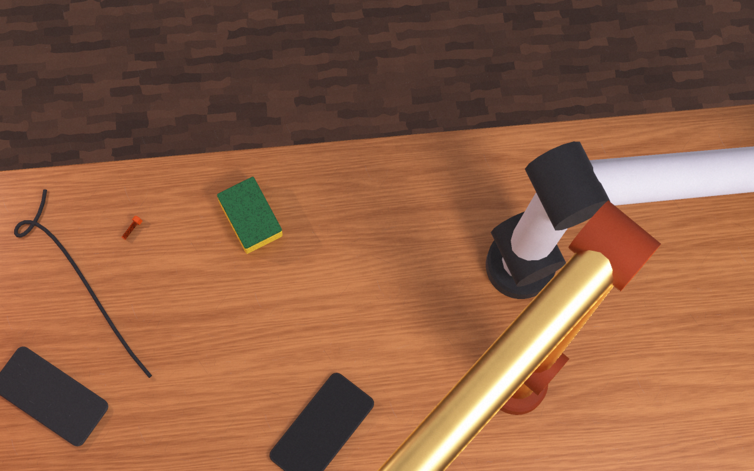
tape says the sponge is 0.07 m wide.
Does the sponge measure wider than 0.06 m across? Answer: yep
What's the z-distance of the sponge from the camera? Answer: 2.45 m
